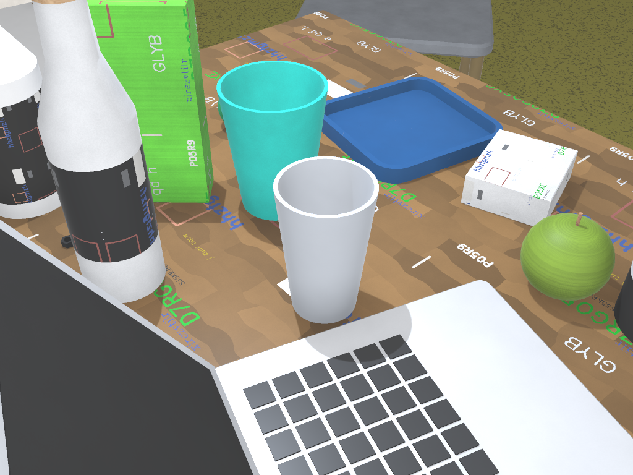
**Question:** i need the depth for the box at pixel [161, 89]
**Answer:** about 51.4 centimeters

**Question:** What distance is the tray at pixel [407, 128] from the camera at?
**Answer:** about 67.5 centimeters

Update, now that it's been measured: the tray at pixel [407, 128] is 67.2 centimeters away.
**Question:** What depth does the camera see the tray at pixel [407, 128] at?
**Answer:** 67.2 centimeters

